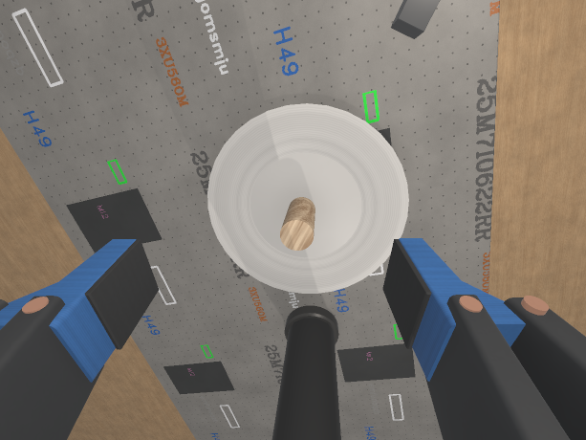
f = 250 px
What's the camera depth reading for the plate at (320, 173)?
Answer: The depth is 33cm.
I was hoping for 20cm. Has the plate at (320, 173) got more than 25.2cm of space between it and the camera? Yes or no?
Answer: yes
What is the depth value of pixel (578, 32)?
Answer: Close to 72cm.
